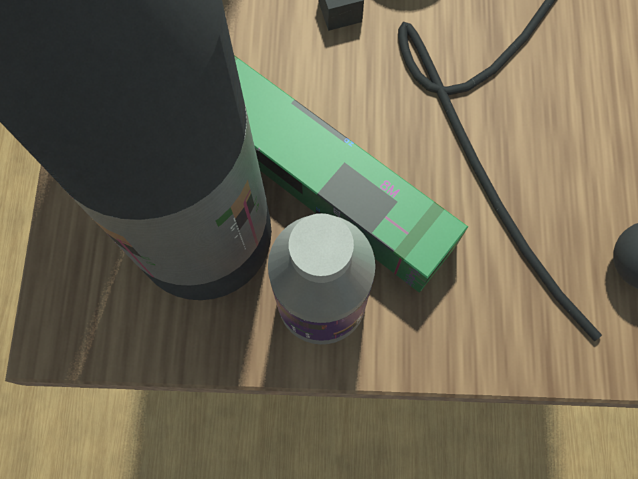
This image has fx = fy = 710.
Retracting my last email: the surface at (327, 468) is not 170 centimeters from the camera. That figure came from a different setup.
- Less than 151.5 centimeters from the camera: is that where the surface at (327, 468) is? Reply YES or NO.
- YES
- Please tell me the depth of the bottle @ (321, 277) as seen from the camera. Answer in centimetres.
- 32.5 centimeters
